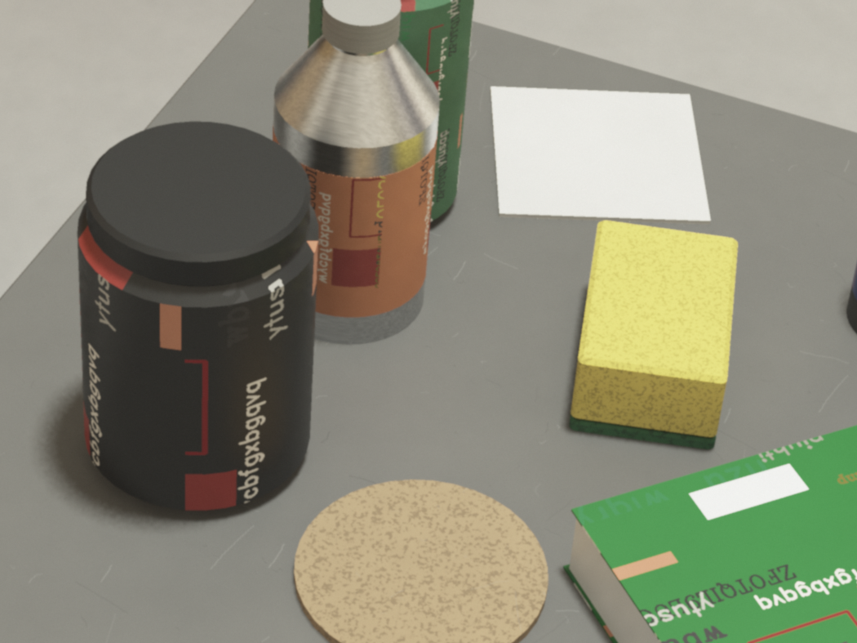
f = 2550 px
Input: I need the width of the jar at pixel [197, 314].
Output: The width across the jar at pixel [197, 314] works out to 3.4 inches.
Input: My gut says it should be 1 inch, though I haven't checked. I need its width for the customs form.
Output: The span of the jar at pixel [197, 314] from edge to edge is 3.4 inches.
